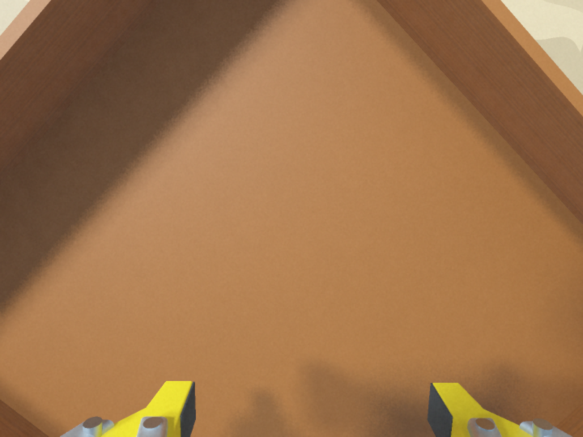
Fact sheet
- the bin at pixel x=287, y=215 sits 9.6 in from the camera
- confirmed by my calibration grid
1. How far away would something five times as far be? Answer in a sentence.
That would be 48 in.
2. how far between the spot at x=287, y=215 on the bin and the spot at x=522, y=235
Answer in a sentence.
I get 5.7 in.
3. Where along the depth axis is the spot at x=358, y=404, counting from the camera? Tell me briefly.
Depth: 10.4 in.
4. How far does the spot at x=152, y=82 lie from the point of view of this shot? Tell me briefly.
9 in from the camera.
